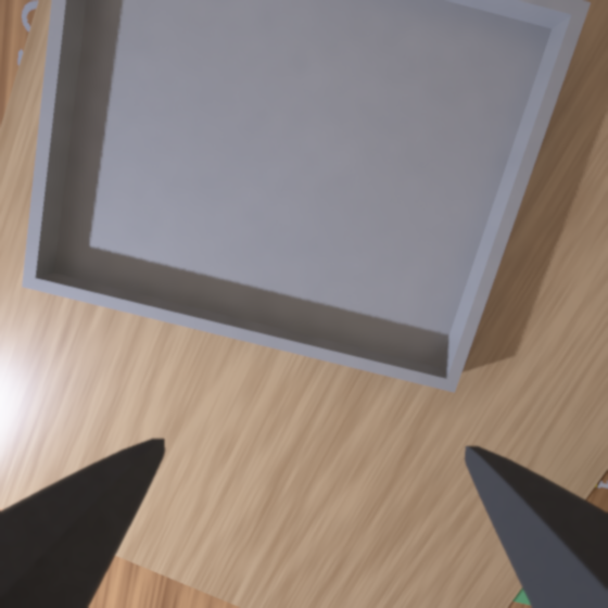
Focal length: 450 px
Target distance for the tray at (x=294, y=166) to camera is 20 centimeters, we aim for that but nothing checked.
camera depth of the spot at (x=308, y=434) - 27.3 centimeters
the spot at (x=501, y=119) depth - 22.7 centimeters
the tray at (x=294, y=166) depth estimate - 23.5 centimeters
